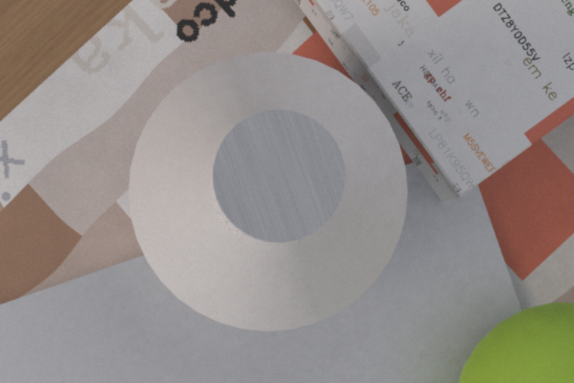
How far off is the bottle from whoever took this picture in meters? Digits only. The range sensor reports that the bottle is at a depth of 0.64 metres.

0.64

